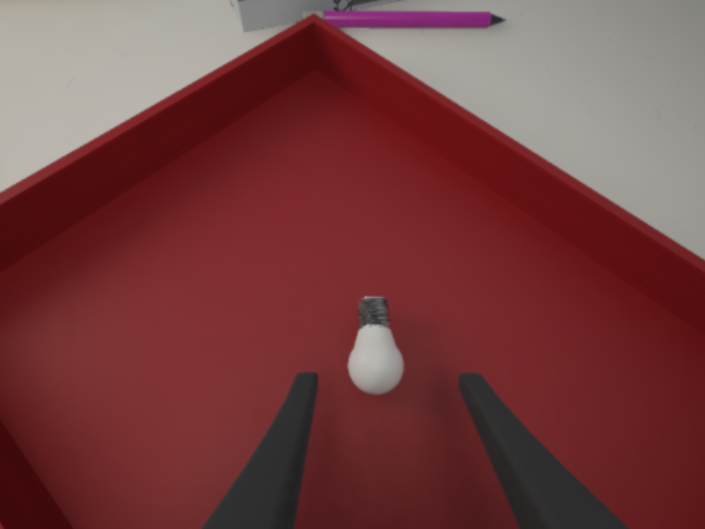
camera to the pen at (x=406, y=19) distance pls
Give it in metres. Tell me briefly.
0.29 metres from the camera.
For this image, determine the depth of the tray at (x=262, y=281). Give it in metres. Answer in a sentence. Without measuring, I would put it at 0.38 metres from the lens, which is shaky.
The depth is 0.195 metres.
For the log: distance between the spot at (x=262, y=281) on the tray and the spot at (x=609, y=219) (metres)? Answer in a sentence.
That's roughly 0.168 metres.
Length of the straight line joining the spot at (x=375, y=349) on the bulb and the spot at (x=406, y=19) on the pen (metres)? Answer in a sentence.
They're about 0.25 metres apart.
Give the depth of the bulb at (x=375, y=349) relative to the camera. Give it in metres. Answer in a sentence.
Its depth is about 0.158 metres.
